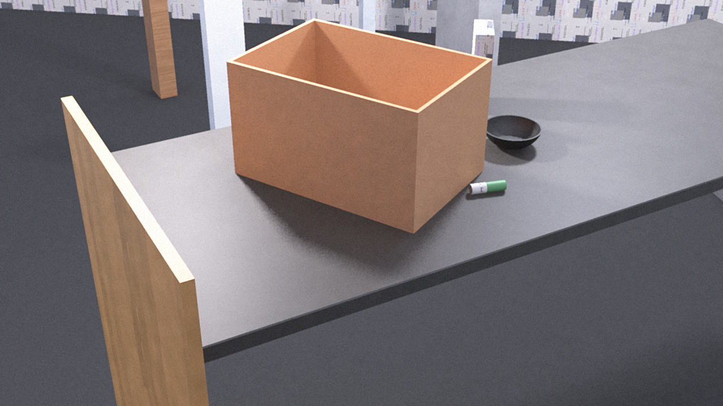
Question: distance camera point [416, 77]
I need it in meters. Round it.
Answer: 1.7 meters

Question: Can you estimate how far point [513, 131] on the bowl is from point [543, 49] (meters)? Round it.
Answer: 3 meters

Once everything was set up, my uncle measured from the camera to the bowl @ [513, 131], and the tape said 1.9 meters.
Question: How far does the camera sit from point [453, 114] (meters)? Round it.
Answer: 1.6 meters

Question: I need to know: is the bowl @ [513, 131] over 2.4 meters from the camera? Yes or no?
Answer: no

